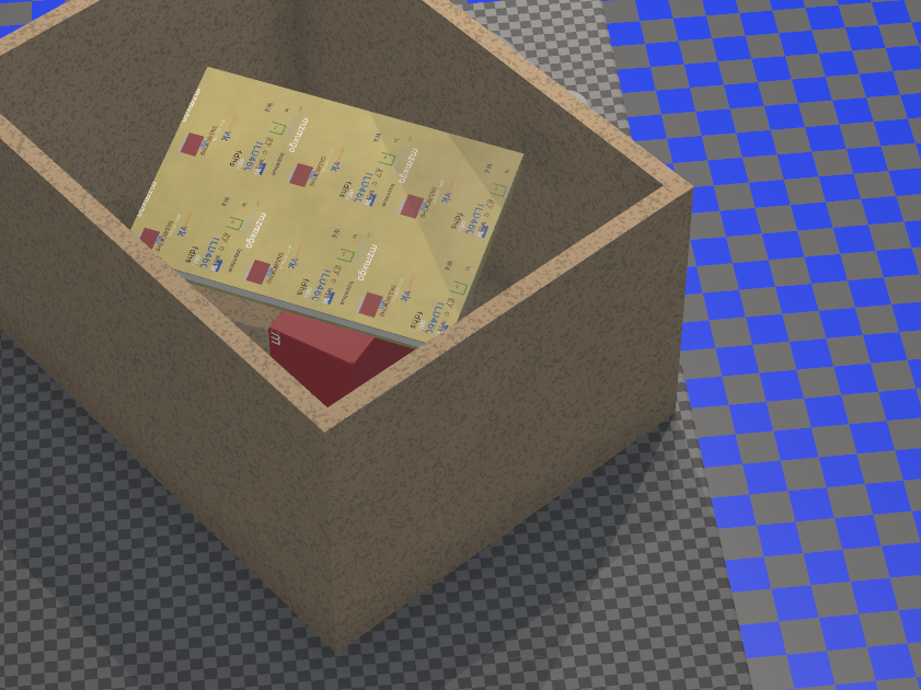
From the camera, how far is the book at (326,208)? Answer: about 1.89 m
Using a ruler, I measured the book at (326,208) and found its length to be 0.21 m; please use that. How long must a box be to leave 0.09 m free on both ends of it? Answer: 0.39 m
